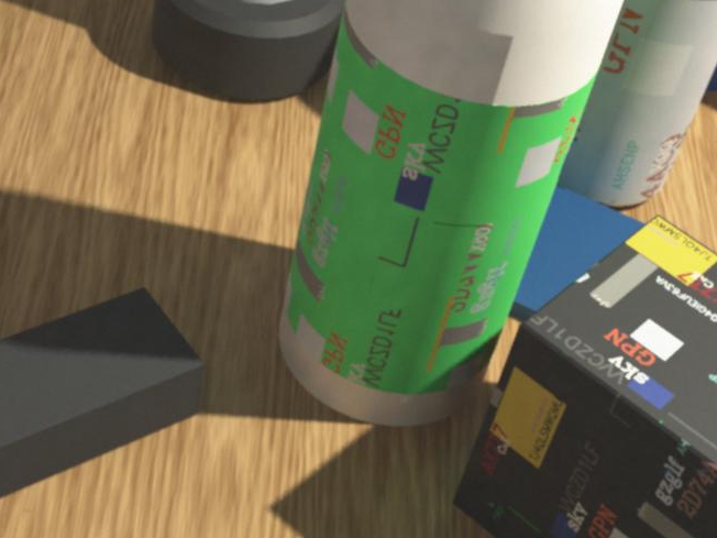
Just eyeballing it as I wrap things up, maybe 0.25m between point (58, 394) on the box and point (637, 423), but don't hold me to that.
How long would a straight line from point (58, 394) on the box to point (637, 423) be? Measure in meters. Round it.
0.15
